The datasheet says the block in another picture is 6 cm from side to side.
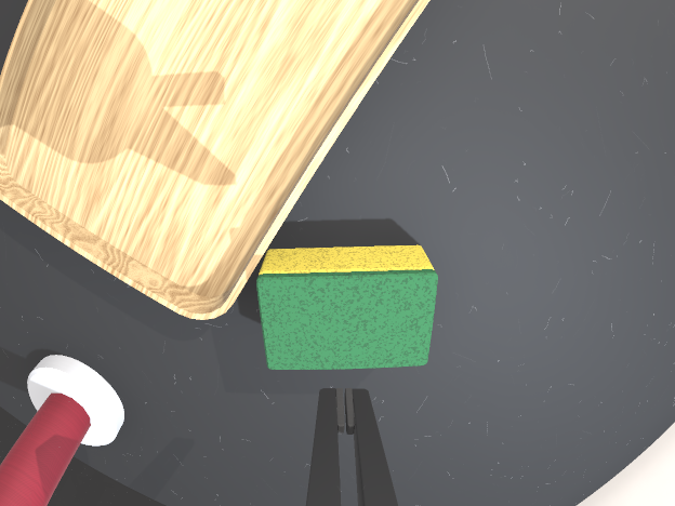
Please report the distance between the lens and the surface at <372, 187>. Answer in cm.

approx. 20.8 centimeters

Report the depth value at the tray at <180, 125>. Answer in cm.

approx. 18.8 centimeters

